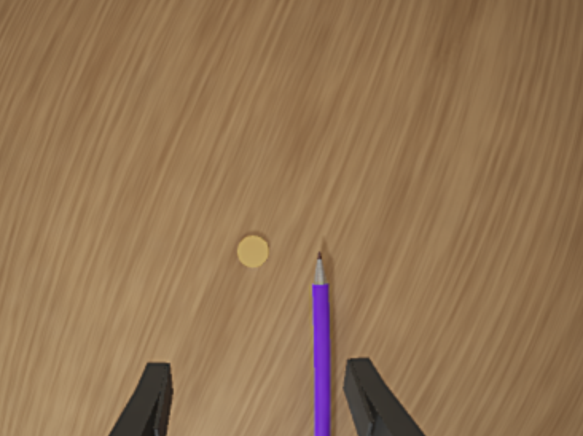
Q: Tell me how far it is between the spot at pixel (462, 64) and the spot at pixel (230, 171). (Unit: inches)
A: about 6.8 in
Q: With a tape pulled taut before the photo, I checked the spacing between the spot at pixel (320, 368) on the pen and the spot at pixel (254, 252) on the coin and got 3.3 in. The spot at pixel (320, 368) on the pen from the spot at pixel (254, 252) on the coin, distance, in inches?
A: 3.3 in
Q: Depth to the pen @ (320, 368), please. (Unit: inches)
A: about 10.4 in
